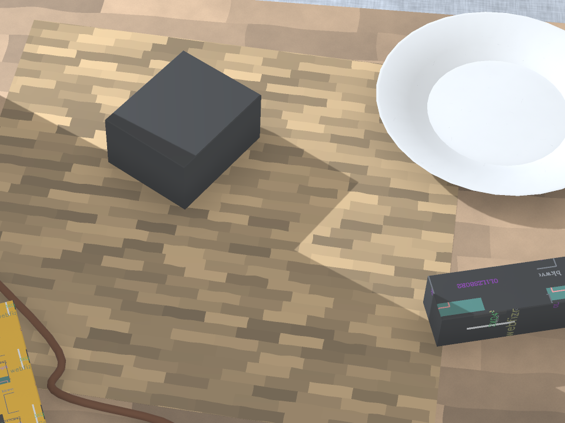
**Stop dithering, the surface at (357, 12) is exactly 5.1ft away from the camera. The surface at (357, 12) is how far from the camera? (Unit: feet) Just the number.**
5.1

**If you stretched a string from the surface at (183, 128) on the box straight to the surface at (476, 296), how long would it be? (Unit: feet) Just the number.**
1

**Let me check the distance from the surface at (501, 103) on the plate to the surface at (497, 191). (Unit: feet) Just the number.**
0.4

